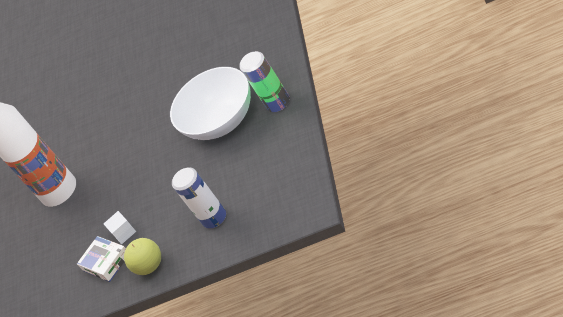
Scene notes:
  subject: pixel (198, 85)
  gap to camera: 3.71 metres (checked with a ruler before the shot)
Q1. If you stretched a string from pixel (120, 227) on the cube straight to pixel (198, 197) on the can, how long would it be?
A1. 0.28 metres

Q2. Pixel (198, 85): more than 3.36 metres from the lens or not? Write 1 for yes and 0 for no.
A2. 1

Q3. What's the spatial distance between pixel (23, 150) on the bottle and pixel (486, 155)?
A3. 1.72 metres

